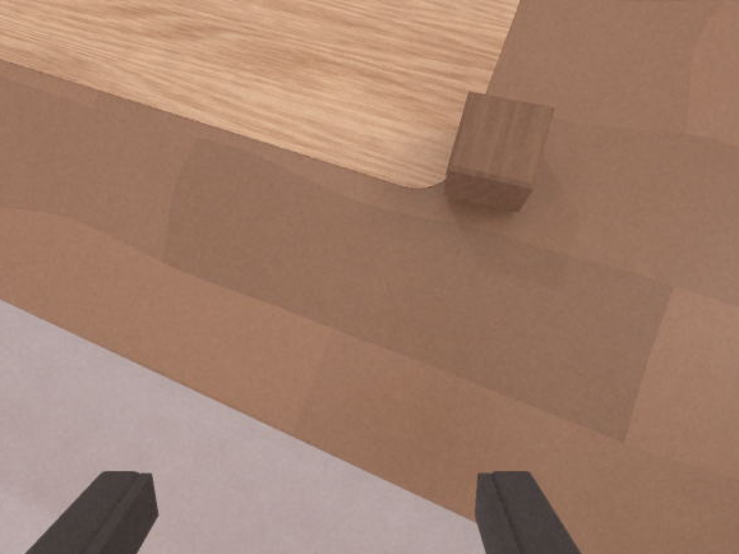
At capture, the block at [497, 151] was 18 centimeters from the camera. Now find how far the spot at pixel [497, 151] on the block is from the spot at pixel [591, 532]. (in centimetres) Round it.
approx. 16 centimeters

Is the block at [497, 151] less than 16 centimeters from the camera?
nope

